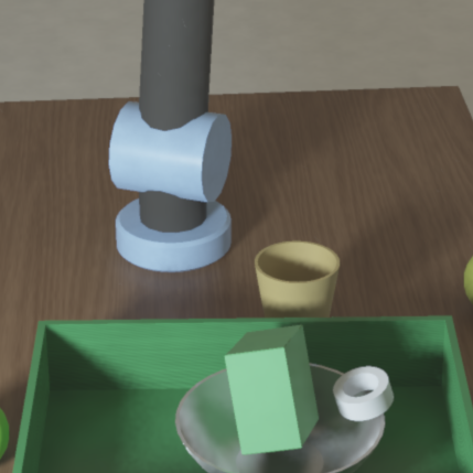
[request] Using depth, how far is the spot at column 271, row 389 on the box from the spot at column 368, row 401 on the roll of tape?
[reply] My estimate is 0.09 m.
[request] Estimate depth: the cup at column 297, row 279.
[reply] It's roughly 1.74 m from the lens.
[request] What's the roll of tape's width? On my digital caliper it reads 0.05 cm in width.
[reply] 0.05 cm can't be right. It looks like about 0.05 m.
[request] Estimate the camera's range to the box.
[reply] The camera is 1.47 m from the box.
